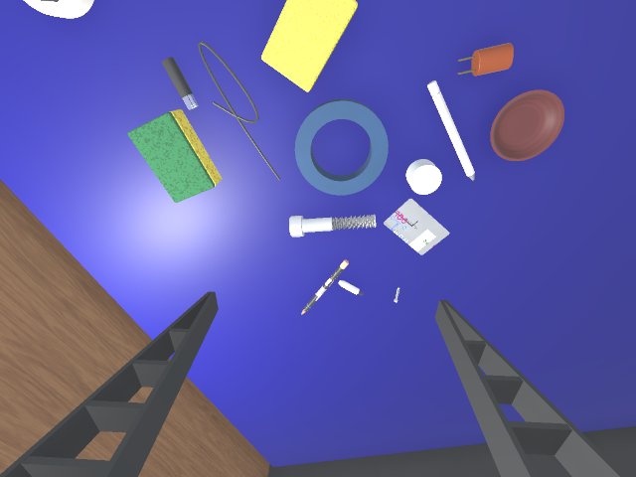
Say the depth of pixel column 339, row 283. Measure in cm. 49
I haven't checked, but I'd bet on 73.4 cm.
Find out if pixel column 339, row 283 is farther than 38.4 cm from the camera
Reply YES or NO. YES.
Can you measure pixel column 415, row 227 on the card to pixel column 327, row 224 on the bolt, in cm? 13.3
